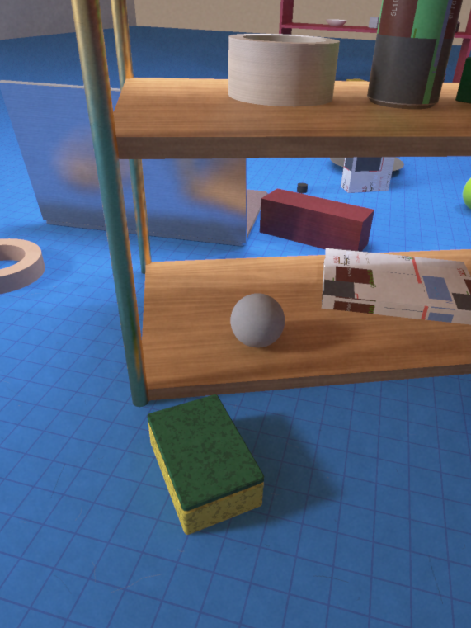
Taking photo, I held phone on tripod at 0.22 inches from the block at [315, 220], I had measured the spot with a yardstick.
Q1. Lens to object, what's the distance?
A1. That 0.22 inches doesn't fit this picture. I'd estimate 28 inches.

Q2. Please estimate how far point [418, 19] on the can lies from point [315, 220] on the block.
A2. 14 inches.

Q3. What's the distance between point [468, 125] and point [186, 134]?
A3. 9 inches.

